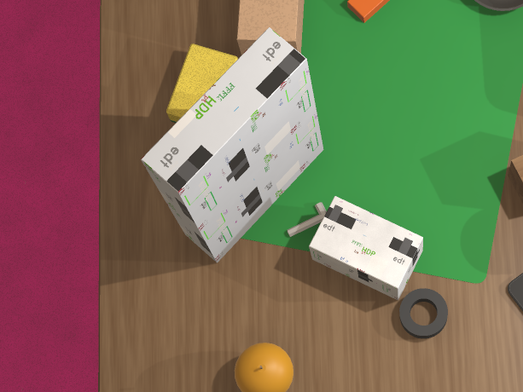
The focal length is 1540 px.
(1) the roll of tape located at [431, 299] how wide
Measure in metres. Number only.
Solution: 0.06
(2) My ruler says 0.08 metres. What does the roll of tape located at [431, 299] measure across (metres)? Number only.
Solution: 0.08
